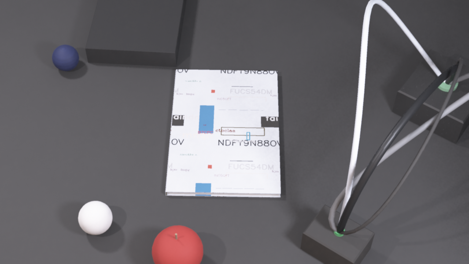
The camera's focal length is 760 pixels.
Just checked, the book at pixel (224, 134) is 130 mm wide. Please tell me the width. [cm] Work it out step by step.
Physical span ~ 13.0 cm (given)
No estimate is needed, so the answer is 13.0 cm.
